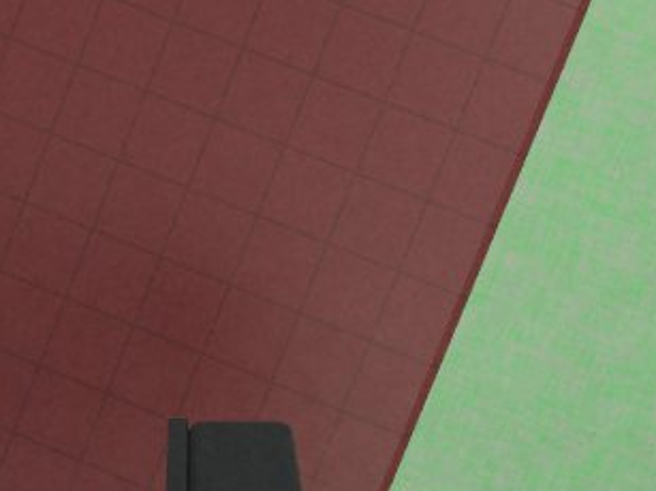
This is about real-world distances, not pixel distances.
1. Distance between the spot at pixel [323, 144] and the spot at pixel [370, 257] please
21 mm
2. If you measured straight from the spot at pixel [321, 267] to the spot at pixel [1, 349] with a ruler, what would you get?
59 mm
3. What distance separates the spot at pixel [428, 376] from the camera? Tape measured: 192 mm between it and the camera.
192 mm
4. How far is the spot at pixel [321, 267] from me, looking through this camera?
189 mm
